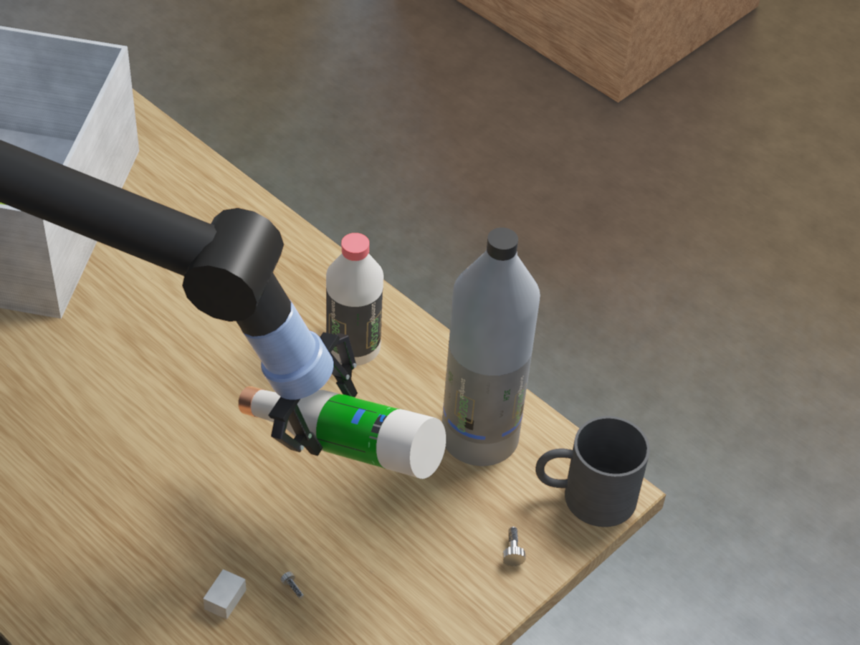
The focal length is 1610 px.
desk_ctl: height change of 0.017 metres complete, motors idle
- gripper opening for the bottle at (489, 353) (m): 0.09
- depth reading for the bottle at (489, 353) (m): 1.64
